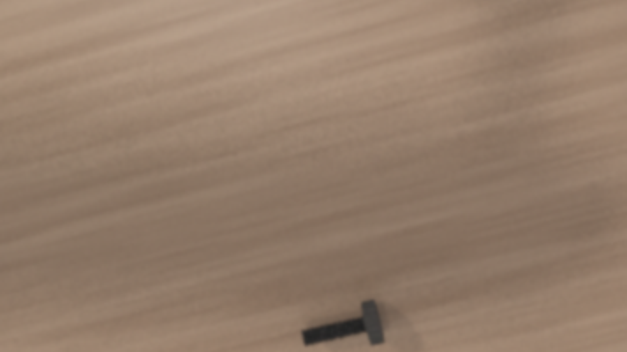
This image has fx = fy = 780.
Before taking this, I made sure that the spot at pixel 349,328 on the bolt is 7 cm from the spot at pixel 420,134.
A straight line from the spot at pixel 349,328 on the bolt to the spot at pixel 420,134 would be 7 cm long.
